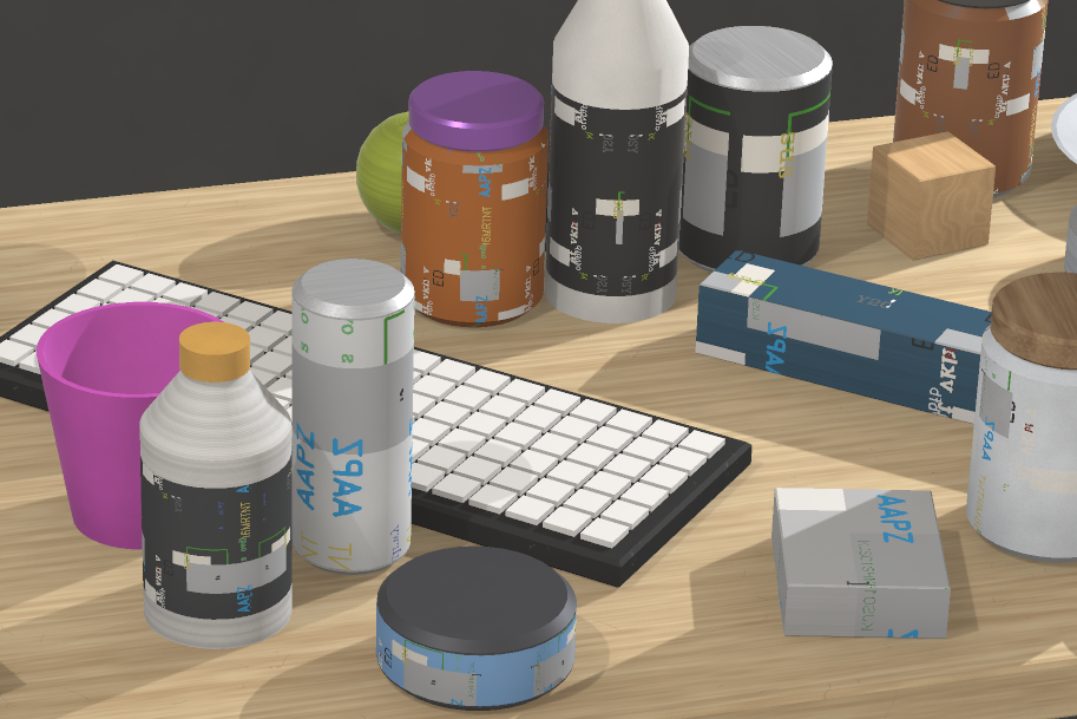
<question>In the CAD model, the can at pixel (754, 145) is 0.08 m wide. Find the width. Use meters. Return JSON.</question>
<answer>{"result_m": 0.08}</answer>
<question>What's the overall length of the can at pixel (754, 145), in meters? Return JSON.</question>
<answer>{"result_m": 0.13}</answer>
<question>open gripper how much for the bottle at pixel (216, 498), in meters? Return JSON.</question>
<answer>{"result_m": 0.07}</answer>
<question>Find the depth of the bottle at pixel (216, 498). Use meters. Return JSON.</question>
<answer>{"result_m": 1.96}</answer>
